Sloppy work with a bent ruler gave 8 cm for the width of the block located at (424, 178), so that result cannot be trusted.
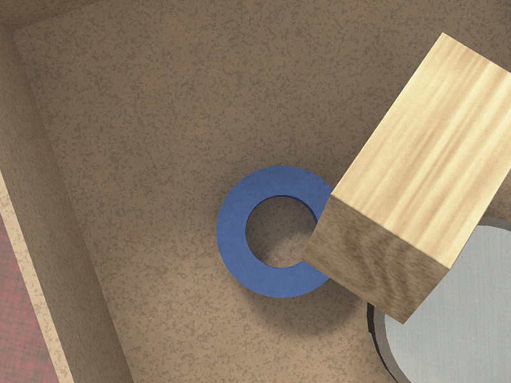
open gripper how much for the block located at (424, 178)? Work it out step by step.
Distance ~ 34.9 cm
Endpoints: (366, 143), (483, 214)
Apparent span = sqrt((483 - 366)**2 + (214 - 143)**2) = 137 px
Focal length ~ 990 px
True span = distance * apparent span / focal length = 34.9 * 137 / 990 = 4.8 cm
